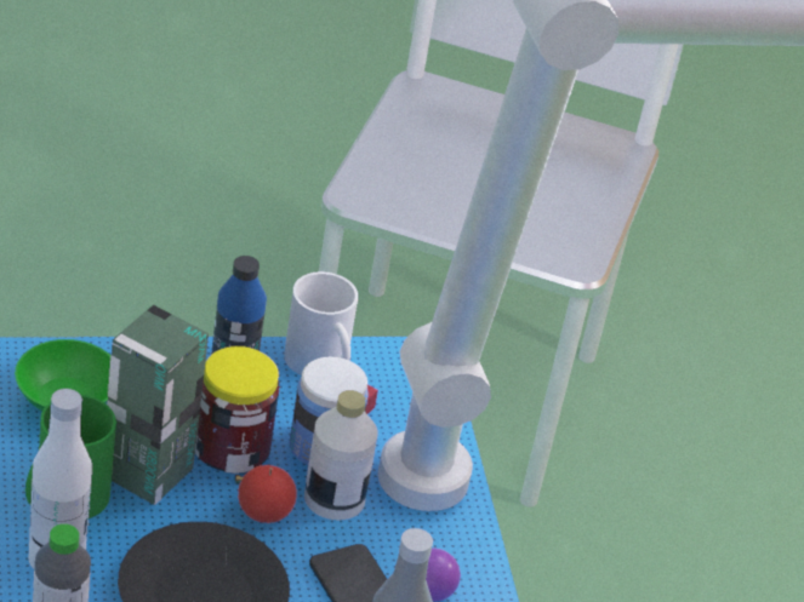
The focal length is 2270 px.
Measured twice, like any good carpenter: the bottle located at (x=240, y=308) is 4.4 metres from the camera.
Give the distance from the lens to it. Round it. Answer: 4.4 metres.
